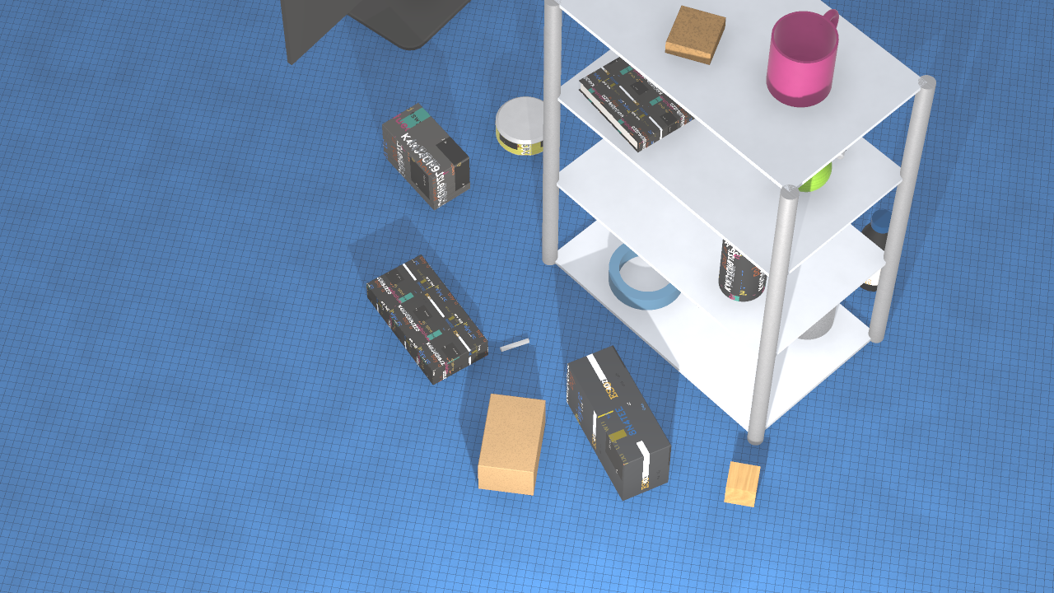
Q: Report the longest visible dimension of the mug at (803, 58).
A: Around 0.11 m
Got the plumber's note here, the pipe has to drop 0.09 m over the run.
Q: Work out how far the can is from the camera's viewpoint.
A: Around 3.72 m
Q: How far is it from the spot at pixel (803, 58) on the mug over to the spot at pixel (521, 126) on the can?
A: Around 0.68 m
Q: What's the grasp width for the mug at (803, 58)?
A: Around 0.08 m
